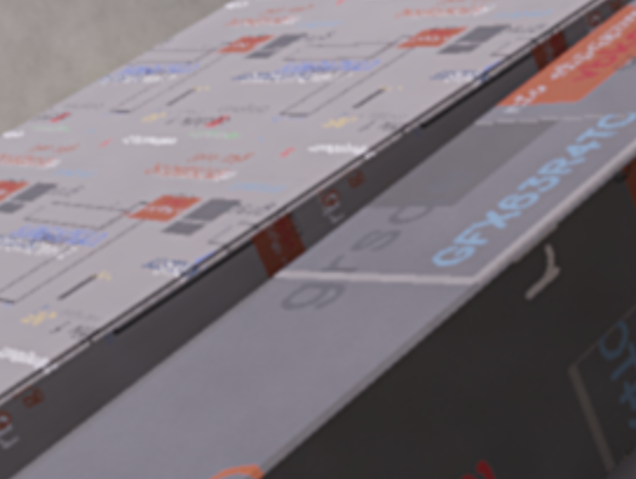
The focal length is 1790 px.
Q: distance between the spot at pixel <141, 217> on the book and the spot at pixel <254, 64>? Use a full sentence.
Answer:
From the spot at pixel <141, 217> on the book to the spot at pixel <254, 64> it is 8.3 cm.
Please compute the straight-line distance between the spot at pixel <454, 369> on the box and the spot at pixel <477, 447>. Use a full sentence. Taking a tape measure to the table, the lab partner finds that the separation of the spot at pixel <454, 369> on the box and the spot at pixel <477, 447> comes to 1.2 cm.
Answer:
Taking depth into account, the spot at pixel <454, 369> on the box and the spot at pixel <477, 447> are 1.2 cm apart.
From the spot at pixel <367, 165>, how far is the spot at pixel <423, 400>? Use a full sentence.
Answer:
The Euclidean distance from the spot at pixel <367, 165> to the spot at pixel <423, 400> measures 10 cm.
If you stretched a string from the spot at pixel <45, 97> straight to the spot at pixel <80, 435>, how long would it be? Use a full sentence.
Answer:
Going straight from the spot at pixel <45, 97> to the spot at pixel <80, 435> covers 358.2 cm.
